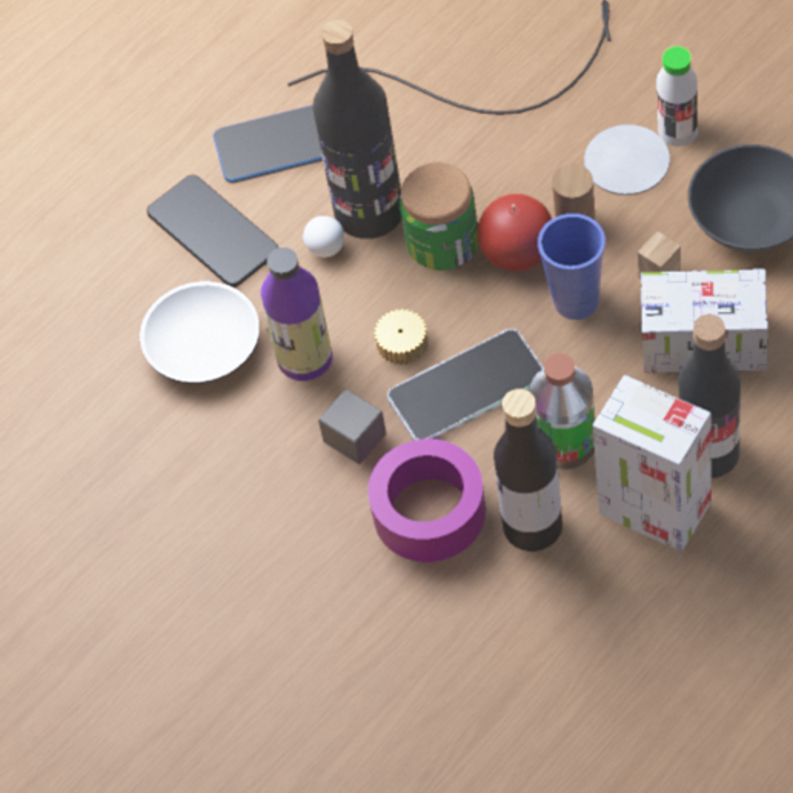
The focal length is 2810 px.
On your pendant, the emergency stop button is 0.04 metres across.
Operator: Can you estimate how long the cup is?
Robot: approximately 0.11 metres
